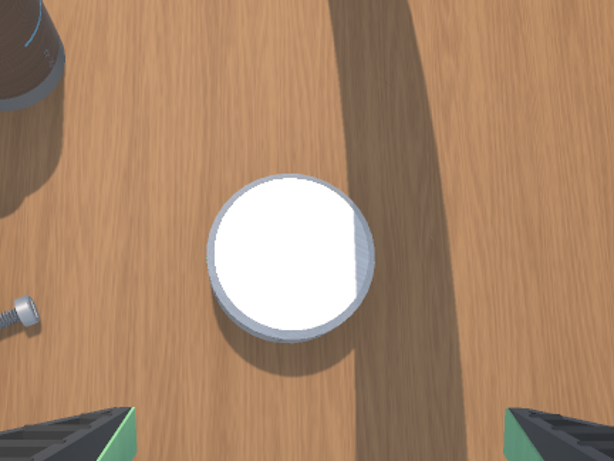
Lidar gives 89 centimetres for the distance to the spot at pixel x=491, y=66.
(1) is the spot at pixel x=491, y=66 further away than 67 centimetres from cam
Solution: yes
